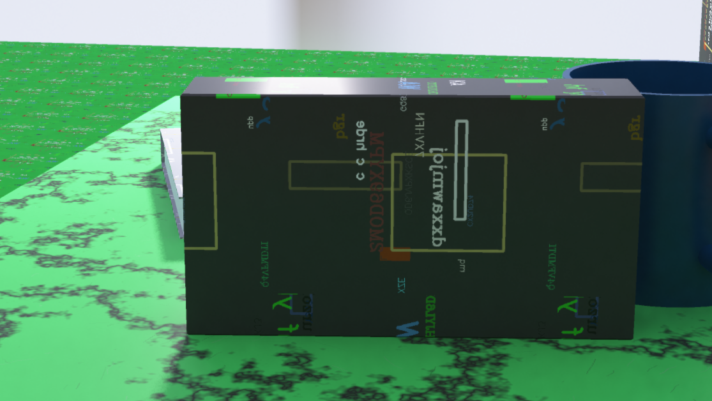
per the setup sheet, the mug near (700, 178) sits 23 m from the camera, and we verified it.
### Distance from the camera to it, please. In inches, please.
I think there's been a mix-up: it looks like 23 inches, not 23 m.

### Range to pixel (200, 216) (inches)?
22 inches

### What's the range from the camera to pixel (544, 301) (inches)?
22 inches

